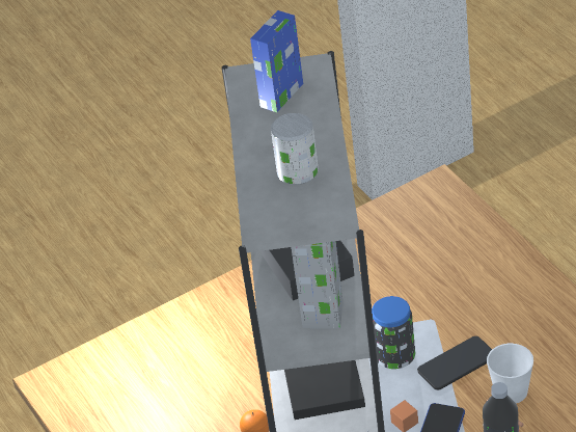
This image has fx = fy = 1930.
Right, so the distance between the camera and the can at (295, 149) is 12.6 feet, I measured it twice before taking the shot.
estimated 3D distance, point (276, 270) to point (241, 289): 1.8 feet
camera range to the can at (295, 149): 12.6 feet
